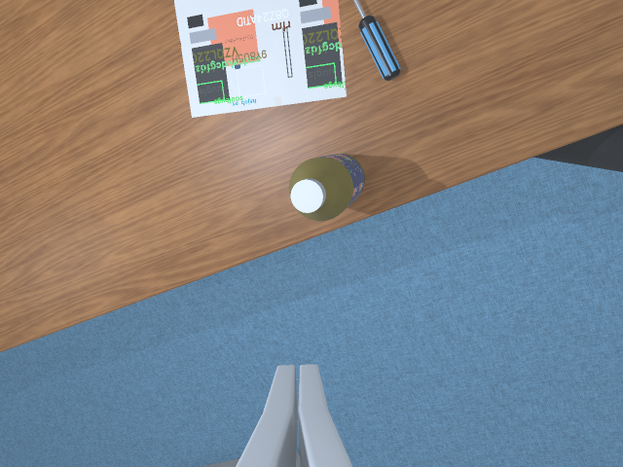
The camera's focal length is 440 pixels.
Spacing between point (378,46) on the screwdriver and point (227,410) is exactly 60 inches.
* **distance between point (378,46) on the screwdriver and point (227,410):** 60 inches
